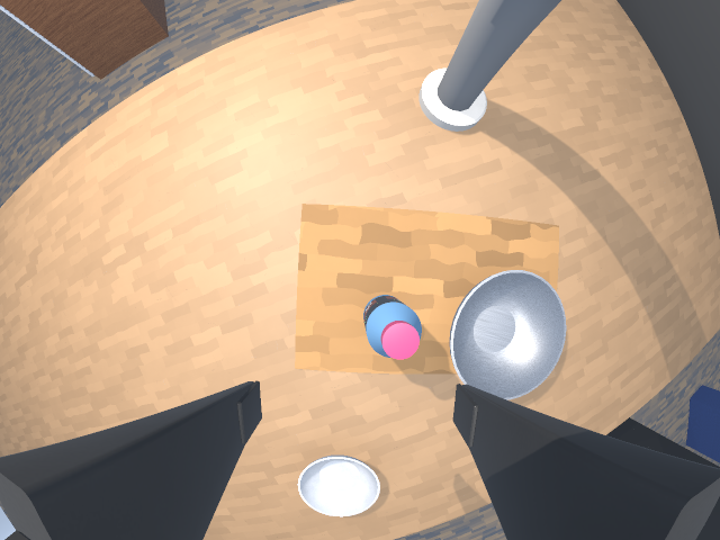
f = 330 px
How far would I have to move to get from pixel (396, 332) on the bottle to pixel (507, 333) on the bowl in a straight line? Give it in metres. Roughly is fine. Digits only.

0.21

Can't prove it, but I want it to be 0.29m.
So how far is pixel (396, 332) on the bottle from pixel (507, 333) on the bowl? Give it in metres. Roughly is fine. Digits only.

0.21

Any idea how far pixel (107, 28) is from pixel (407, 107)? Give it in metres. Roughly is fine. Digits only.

1.7

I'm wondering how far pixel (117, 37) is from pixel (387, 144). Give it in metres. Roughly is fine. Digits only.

1.74

